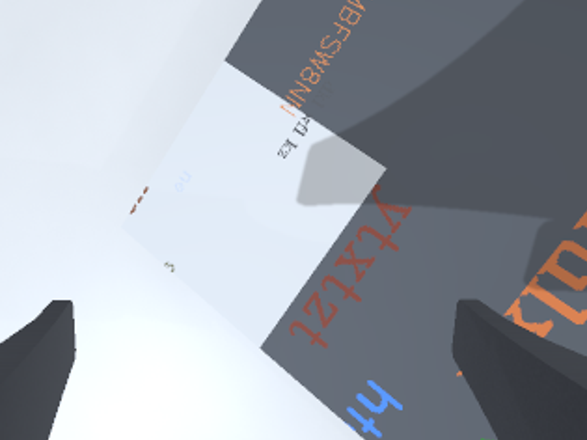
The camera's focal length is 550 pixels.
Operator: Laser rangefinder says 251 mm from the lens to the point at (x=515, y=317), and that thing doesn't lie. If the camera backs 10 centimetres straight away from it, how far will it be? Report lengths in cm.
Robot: 35.1 centimetres.
